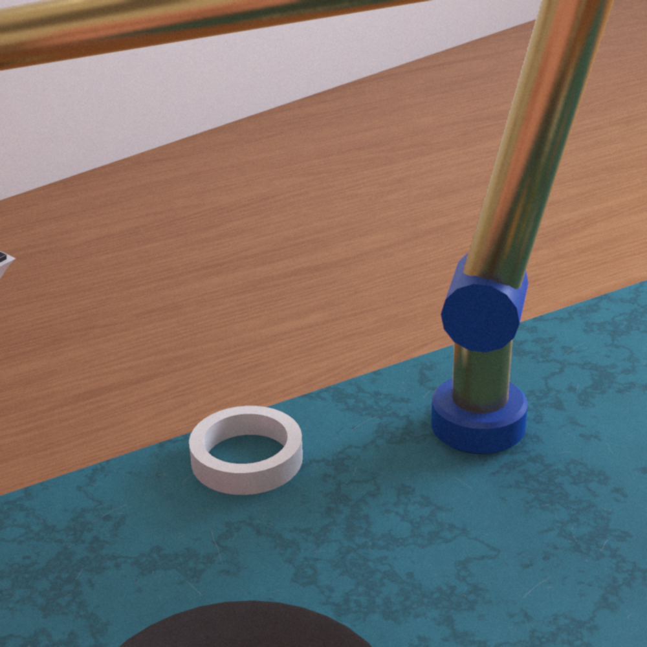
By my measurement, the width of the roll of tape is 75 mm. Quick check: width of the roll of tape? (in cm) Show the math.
Actual span = 7.5 cm (from the question)
So the width is 7.5 cm.
